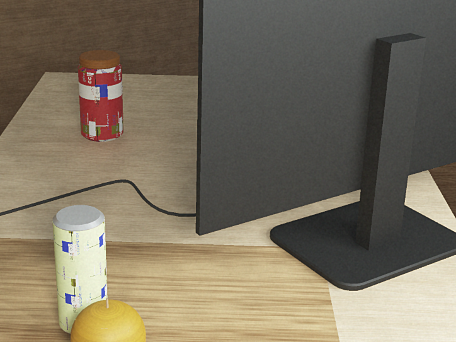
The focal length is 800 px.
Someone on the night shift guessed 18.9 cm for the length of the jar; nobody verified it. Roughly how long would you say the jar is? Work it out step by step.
Depth ≈ 134.3 cm
Edges: (99, 50), (101, 141)
Size in the image = √((101 − 99)² + (141 − 50)²) = 91 px
Actual size = depth × size in the image ÷ focal length = 134.3 × 91 ÷ 800 = 15.3 cm
